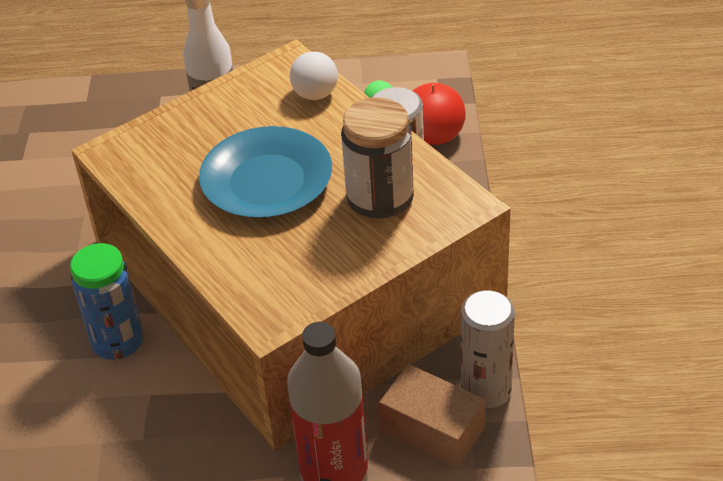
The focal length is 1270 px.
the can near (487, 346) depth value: 126.7 cm.
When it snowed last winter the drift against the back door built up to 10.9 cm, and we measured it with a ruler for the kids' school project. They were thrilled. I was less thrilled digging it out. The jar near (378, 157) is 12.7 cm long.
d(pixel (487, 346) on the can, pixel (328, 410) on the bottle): 19.3 cm.
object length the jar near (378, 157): 12.7 cm.
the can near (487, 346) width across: 5.1 cm.
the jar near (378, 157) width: 6.9 cm.
